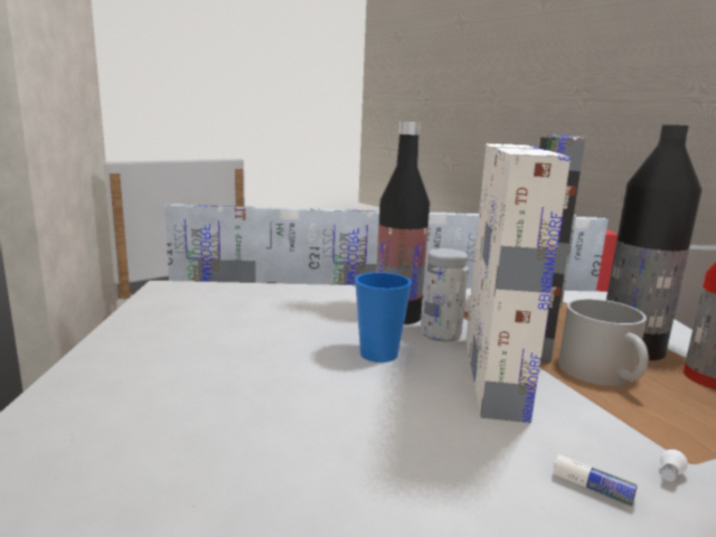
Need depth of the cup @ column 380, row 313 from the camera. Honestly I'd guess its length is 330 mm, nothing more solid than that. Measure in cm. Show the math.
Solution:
True size ≈ 12.0 cm
Edges: (383, 272), (383, 361)
Size in pixels = 361 − 272 = 89 px
Focal length ≈ 530 px
Depth = focal length × true size / size in pixels = 530 × 12.0 / 89 = 71.5 cm
